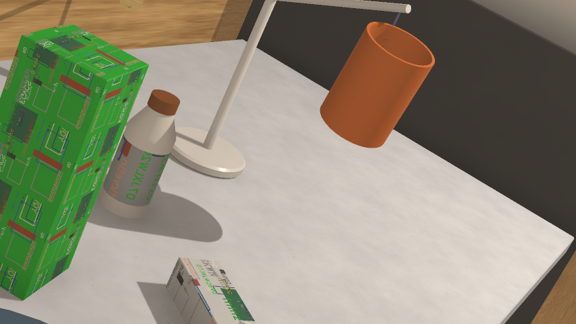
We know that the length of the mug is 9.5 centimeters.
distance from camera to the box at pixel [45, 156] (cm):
54.7
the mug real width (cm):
5.5
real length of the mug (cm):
9.5
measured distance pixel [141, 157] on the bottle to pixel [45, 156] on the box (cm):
15.6
